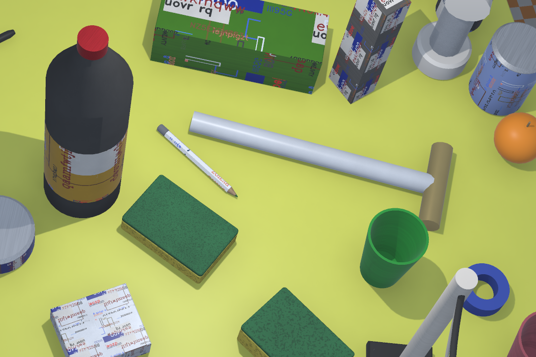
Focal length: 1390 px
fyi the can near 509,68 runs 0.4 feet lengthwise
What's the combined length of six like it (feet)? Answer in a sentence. That would be 2.4 feet.
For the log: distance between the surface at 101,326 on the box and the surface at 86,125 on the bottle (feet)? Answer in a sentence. It comes to 0.8 feet.
